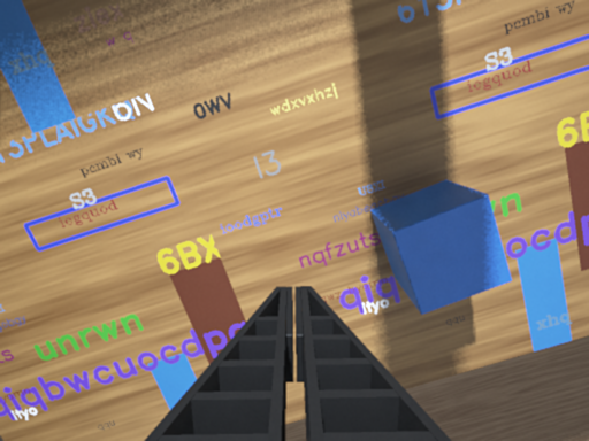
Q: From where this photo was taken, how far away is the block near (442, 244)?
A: 0.189 metres
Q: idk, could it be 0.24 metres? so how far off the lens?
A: 0.189 metres
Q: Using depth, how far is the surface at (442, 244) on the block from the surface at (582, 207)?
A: 0.123 metres
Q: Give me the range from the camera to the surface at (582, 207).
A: 0.239 metres
